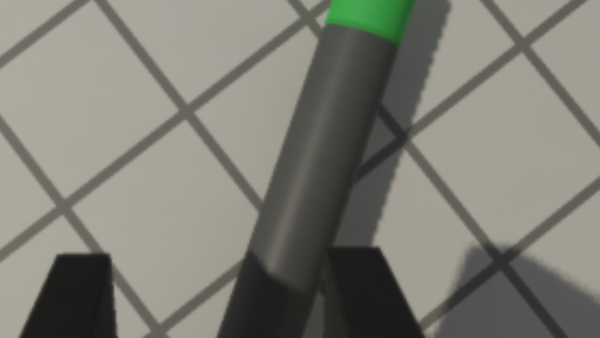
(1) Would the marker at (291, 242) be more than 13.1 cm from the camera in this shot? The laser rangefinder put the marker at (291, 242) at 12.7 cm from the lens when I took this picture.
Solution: No.
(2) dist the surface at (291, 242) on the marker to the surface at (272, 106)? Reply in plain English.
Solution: It comes to 2.6 cm.
